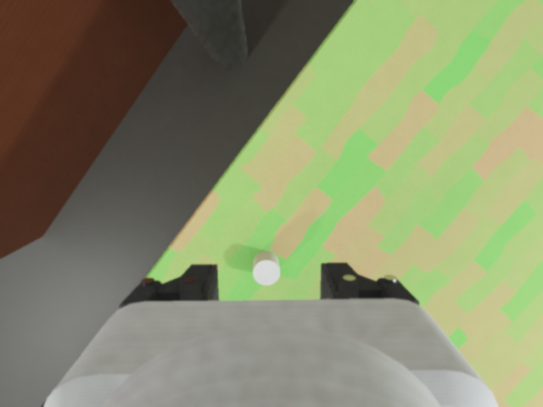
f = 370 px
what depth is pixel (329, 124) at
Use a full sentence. Pixel (329, 124) is at a depth of 34.1 centimeters.
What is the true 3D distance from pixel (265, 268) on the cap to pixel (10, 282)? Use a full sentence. Going straight from pixel (265, 268) on the cap to pixel (10, 282) covers 100.5 centimeters.
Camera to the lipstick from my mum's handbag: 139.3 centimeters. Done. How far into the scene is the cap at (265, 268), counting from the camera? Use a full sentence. Along the camera's viewing axis, the cap at (265, 268) is 34.3 centimeters out.
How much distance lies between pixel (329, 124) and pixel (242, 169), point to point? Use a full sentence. The direct distance between pixel (329, 124) and pixel (242, 169) works out to 9.1 centimeters.
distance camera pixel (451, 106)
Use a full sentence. The camera sees pixel (451, 106) at a depth of 34.2 centimeters.
